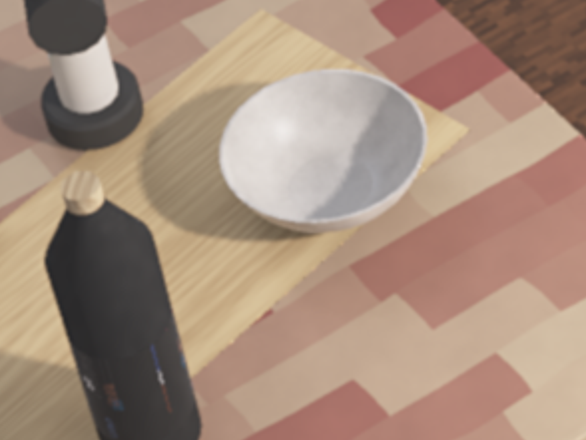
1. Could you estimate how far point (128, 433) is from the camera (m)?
2.01 metres
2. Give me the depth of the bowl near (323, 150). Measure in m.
2.26 metres
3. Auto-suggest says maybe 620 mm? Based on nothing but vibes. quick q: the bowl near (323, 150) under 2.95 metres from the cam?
Yes
